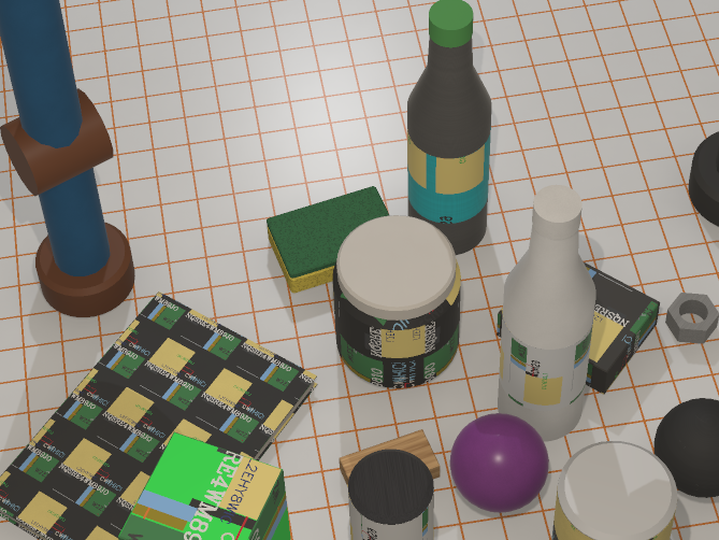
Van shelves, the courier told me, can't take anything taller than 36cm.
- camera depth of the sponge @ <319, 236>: 145cm
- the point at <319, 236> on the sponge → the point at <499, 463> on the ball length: 25cm
